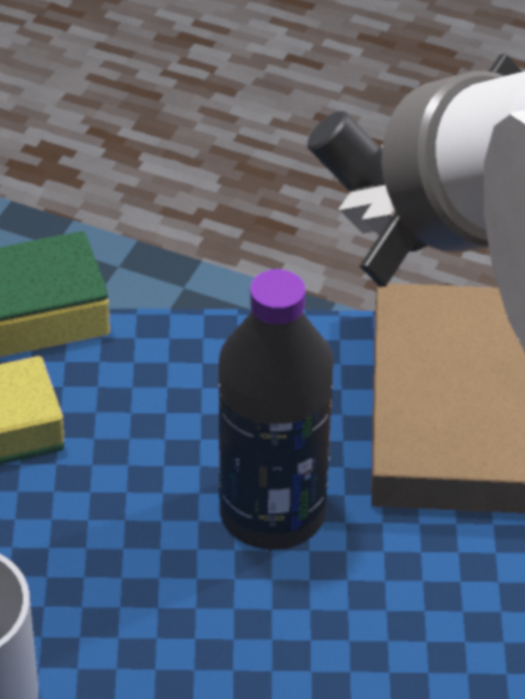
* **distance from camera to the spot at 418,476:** 1.4 m.
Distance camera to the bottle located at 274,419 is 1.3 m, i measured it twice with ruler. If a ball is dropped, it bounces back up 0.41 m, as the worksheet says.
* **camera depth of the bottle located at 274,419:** 1.3 m.
